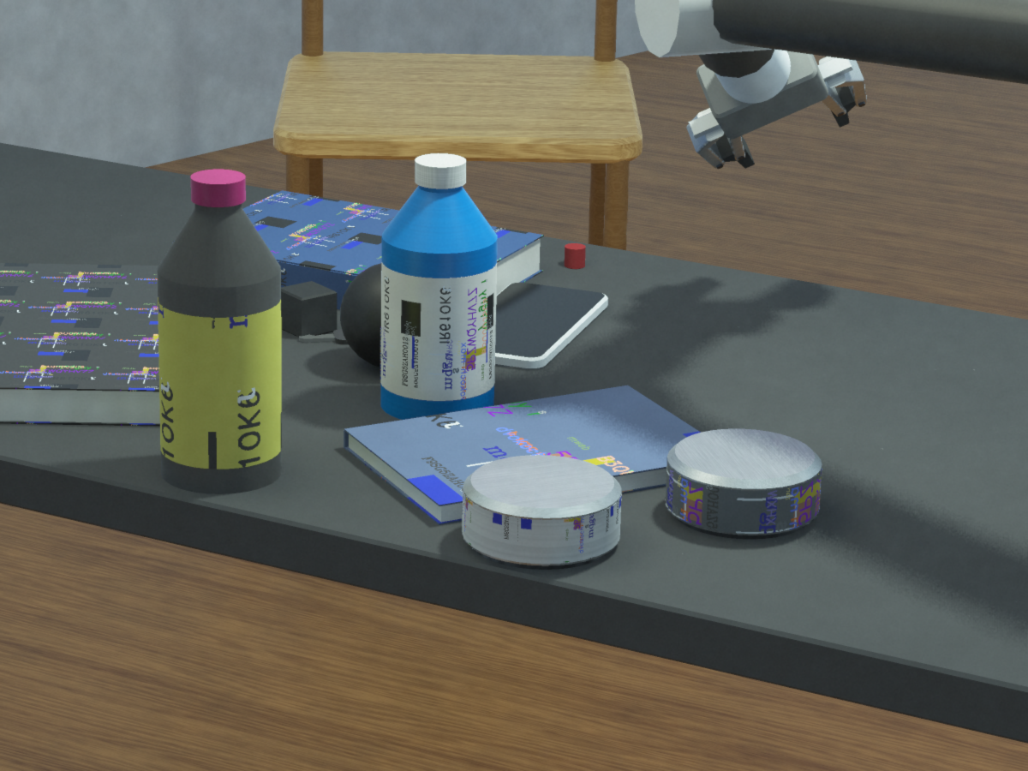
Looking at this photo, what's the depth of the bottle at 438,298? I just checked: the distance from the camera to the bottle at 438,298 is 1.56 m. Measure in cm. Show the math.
Depth ~ 156.0 cm (given)
So the depth is 156.0 cm.
